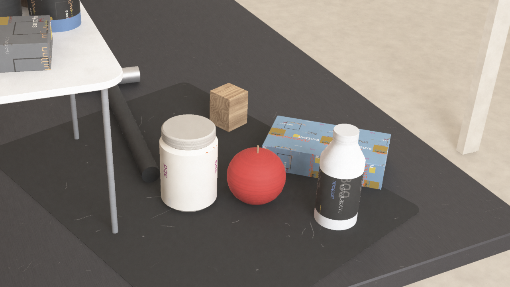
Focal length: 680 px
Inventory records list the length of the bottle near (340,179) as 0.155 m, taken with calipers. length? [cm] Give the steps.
Real size ≈ 15.5 cm, as given
There's nothing to calculate: the length is 15.5 cm.
